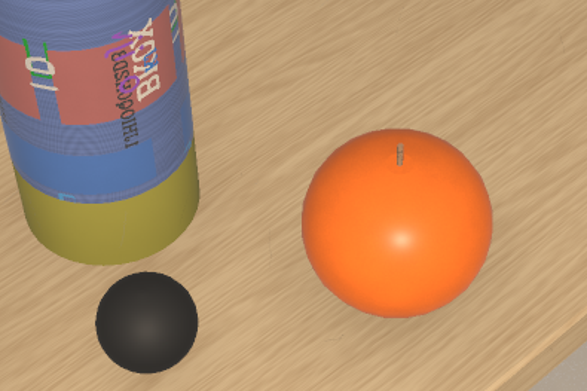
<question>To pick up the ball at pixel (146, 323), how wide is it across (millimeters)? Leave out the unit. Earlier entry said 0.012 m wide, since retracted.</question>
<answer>39</answer>
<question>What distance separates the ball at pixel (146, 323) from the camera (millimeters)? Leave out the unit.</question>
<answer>573</answer>
